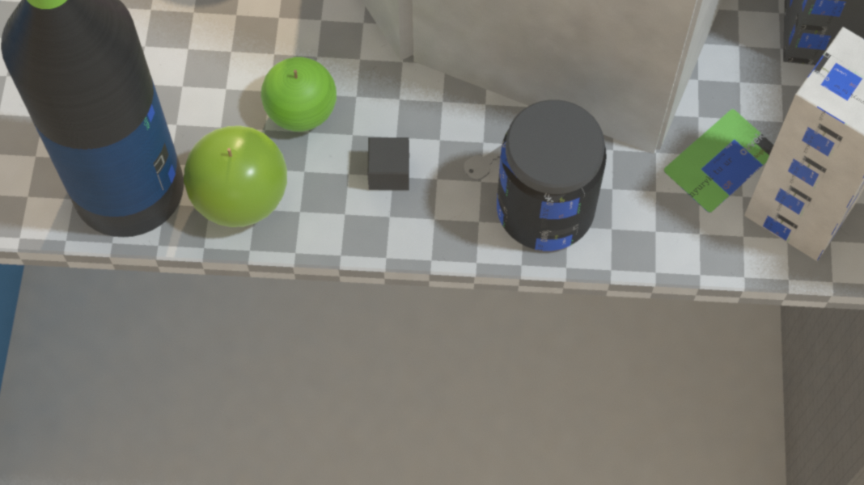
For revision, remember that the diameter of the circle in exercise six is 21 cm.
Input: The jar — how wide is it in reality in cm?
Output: Roughly 7.8 cm.
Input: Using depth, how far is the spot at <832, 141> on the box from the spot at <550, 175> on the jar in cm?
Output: roughly 20.6 cm
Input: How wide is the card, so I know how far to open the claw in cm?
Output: Close to 5.3 cm.
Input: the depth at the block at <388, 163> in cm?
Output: 126.8 cm.
